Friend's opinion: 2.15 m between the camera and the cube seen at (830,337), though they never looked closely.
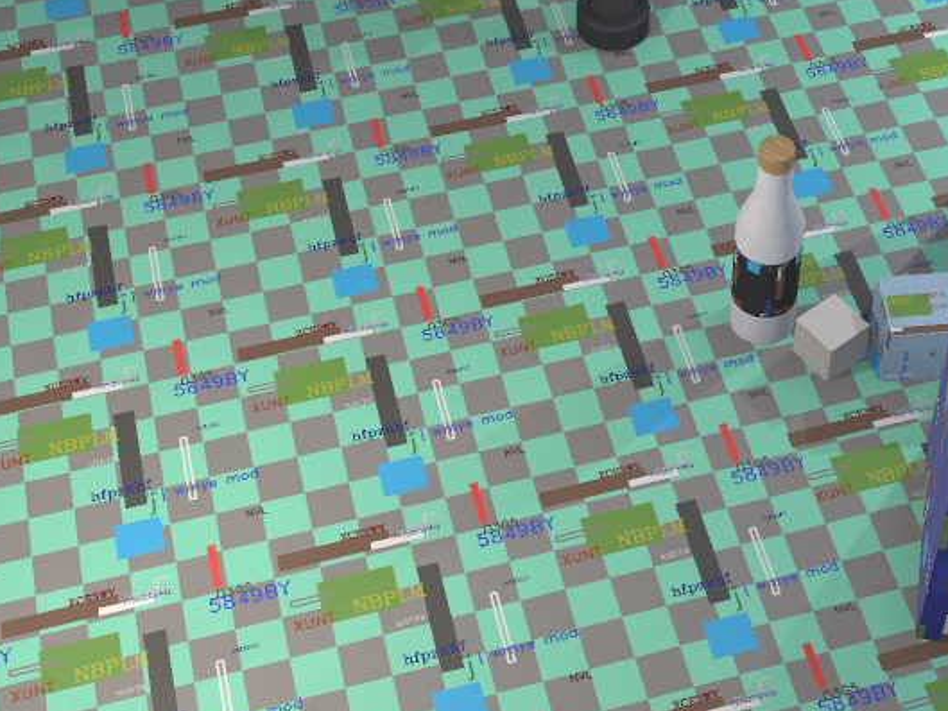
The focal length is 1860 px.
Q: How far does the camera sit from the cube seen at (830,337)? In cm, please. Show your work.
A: True span ~ 6.5 cm
Edges: (807, 314), (856, 363)
Span in the image = sqrt((856 - 807)**2 + (363 - 314)**2) = 69 px
Depth = focal length * true span / span in the image = 1860 * 6.5 / 69 = 175.2 cm
